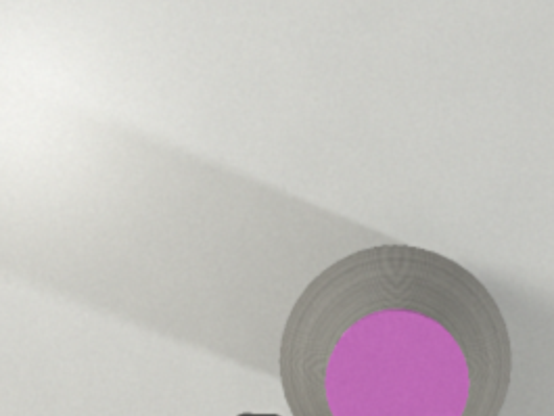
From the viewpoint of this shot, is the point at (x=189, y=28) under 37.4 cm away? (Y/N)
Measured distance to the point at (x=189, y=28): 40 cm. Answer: N.
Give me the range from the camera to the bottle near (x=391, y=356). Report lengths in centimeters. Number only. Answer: 24.3
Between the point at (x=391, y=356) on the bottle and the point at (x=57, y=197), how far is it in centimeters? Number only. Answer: 18.5
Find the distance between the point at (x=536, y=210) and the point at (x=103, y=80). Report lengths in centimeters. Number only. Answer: 14
